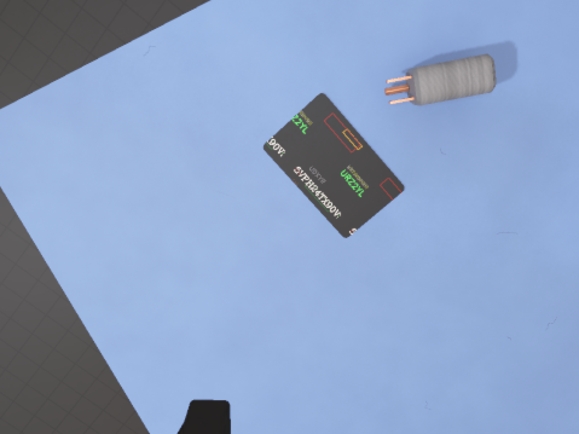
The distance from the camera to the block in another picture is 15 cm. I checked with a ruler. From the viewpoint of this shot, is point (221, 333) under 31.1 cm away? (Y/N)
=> N
